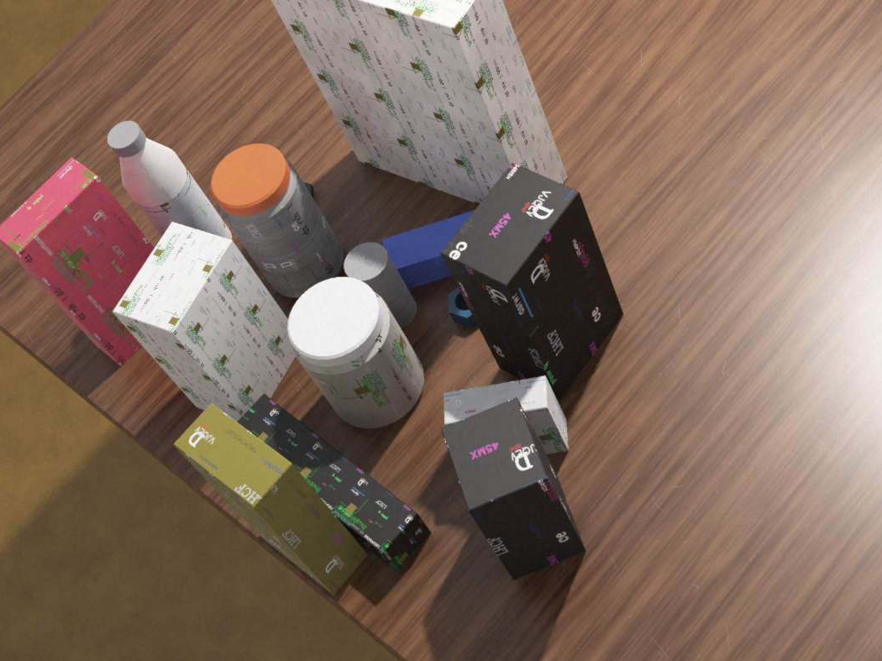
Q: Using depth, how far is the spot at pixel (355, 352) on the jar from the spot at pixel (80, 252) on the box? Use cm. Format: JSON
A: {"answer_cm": 27.5}
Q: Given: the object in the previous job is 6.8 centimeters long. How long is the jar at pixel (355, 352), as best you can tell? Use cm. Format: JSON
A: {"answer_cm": 13.4}
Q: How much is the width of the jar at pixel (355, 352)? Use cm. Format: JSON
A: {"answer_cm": 8.1}
